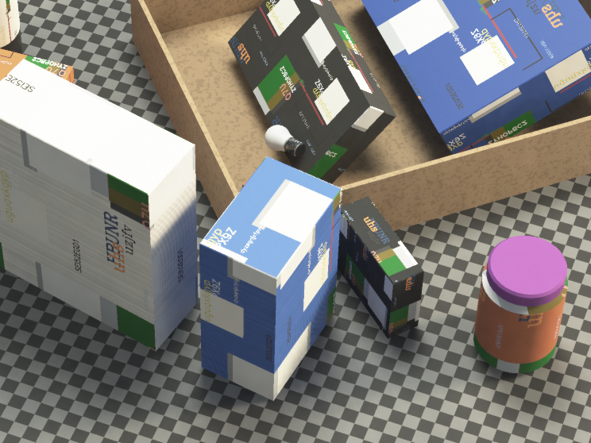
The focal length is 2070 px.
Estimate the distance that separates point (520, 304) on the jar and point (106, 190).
approximately 34 cm
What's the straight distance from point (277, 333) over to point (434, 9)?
approximately 40 cm
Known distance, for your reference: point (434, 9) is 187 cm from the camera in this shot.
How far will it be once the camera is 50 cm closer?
137 cm
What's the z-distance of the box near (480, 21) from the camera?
approximately 184 cm
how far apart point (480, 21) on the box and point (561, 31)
approximately 8 cm
